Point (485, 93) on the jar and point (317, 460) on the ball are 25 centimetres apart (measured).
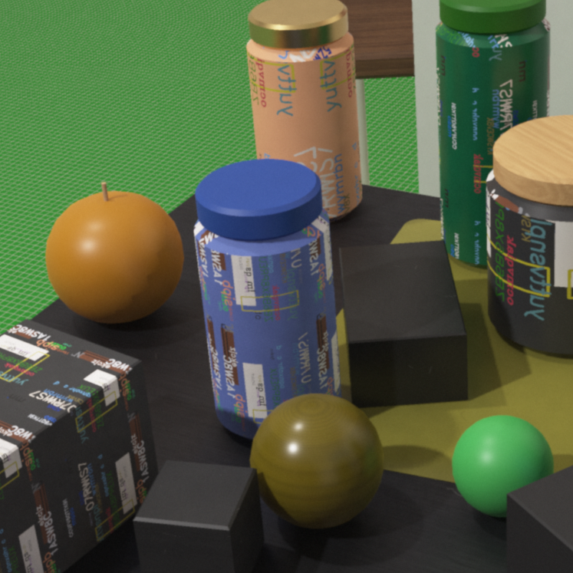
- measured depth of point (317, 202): 62.5 centimetres
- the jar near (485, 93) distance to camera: 74.2 centimetres
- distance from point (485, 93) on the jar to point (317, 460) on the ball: 25 centimetres
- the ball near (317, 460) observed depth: 58.3 centimetres
